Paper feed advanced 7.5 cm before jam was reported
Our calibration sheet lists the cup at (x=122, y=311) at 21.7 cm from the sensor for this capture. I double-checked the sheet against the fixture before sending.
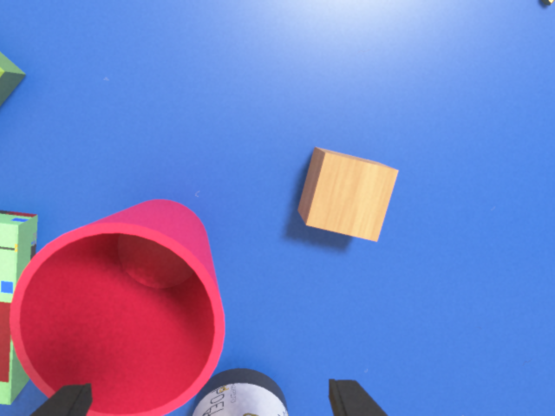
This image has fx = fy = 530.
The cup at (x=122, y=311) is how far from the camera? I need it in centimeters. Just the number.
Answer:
21.7
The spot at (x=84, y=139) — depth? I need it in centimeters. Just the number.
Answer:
23.4
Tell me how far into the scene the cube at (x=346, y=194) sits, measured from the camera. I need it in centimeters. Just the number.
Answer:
21.7
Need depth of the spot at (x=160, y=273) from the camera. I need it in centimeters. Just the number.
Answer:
24.5
